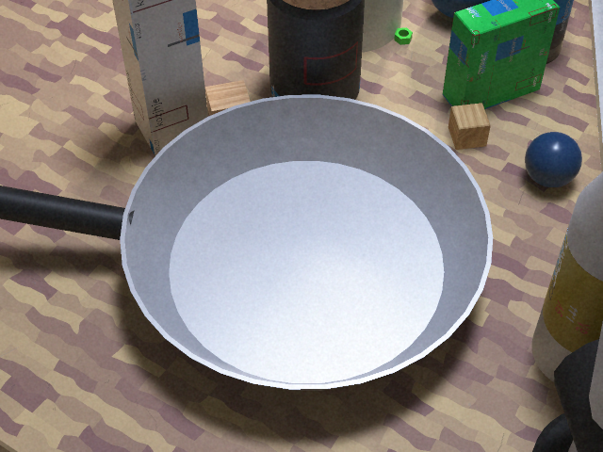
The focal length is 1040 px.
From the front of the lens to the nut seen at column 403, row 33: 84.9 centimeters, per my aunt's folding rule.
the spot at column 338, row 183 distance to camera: 74.9 centimeters.
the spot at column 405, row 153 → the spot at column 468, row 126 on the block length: 5.6 centimeters.
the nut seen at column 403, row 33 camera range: 84.9 centimeters.
